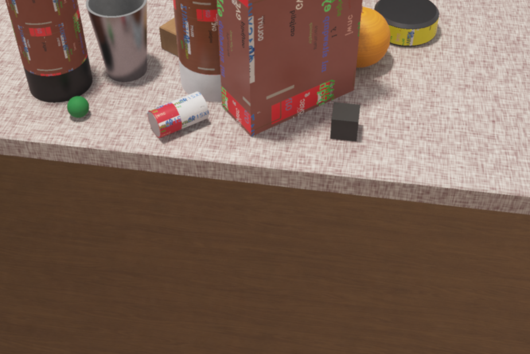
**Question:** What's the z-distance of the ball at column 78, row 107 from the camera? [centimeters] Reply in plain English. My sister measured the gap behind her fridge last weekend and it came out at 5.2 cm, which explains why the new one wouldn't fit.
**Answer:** In camera coordinates, the ball at column 78, row 107 has a depth of 81.4 cm.

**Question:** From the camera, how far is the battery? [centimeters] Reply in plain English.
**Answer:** The camera sees the battery at a depth of 79.2 cm.

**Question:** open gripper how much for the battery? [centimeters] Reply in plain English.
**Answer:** Measured across, the battery comes to 3.2 cm.

